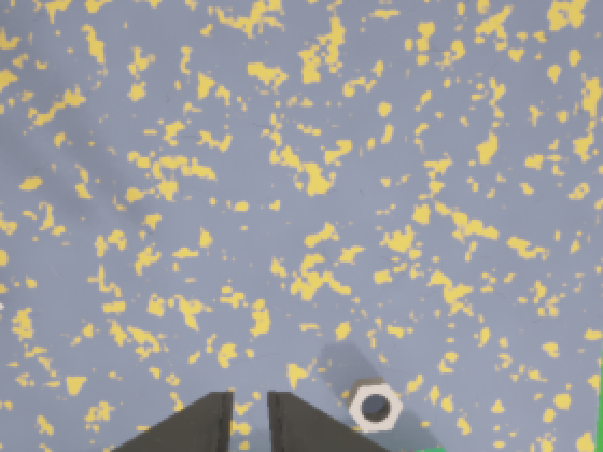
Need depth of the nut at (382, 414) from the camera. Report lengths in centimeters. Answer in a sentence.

The range from the camera to the nut at (382, 414) is 16.4 centimetres.

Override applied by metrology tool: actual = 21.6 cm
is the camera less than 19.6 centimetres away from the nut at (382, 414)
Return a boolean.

false

